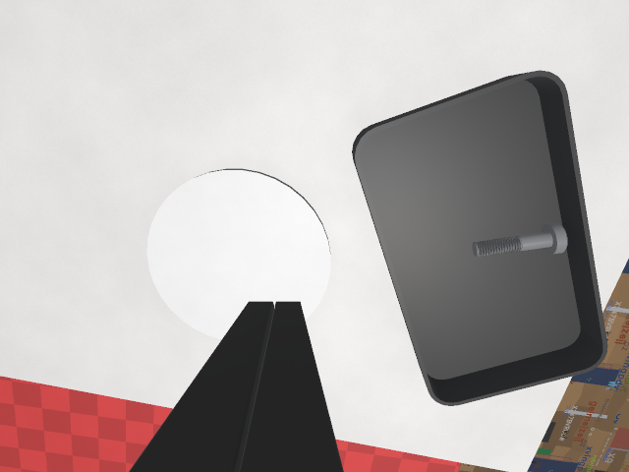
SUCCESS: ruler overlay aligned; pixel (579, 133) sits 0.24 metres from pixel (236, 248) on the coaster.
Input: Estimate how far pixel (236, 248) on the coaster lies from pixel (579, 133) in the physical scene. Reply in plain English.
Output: It comes to 0.24 metres.
